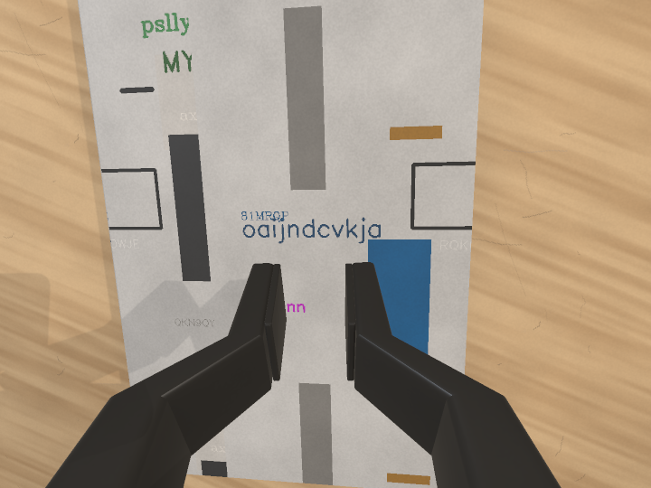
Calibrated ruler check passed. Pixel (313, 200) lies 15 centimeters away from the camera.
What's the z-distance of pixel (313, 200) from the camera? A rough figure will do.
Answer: 15 centimeters
